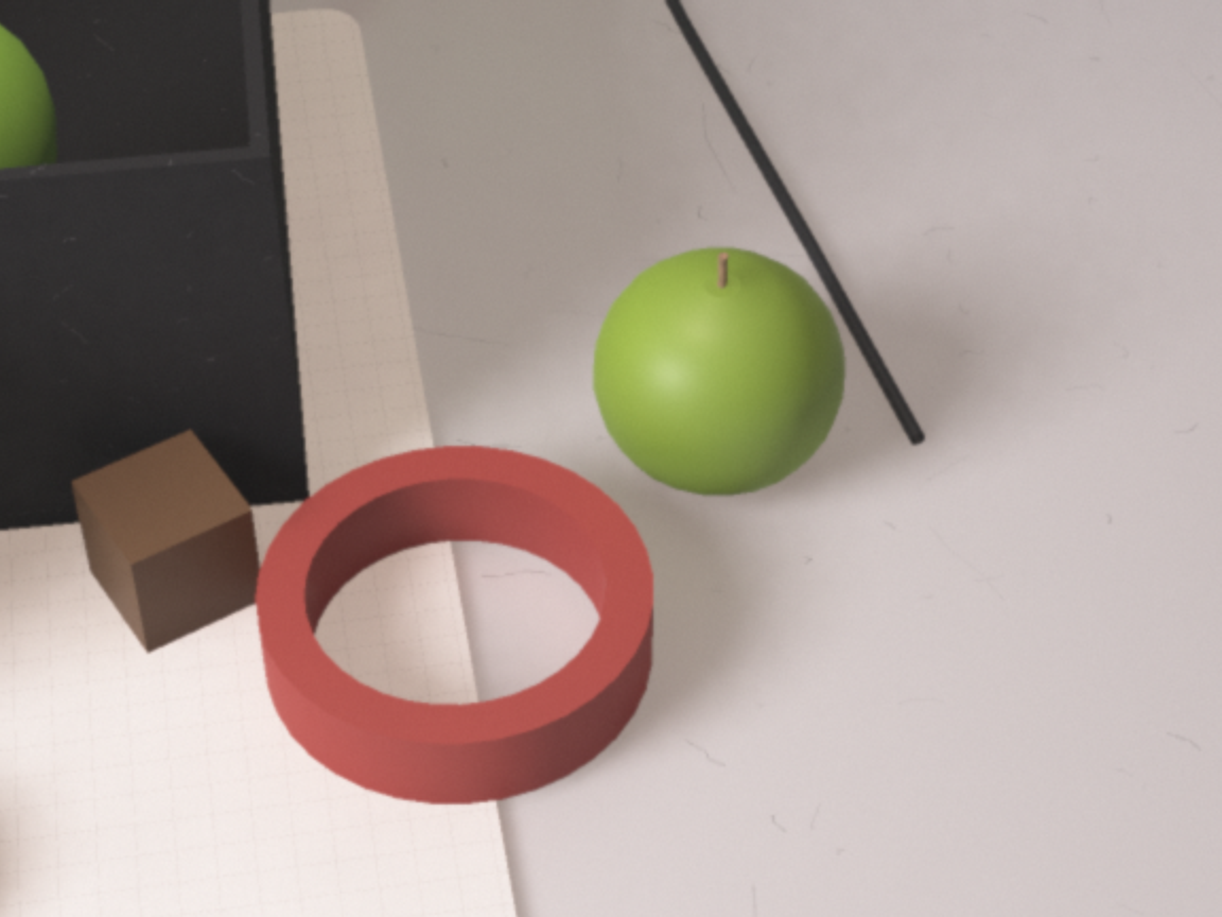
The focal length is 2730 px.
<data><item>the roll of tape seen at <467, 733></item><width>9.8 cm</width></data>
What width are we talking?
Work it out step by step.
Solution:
Physical size ~ 9.8 cm, as given
There's nothing to calculate: the width is 9.8 cm.
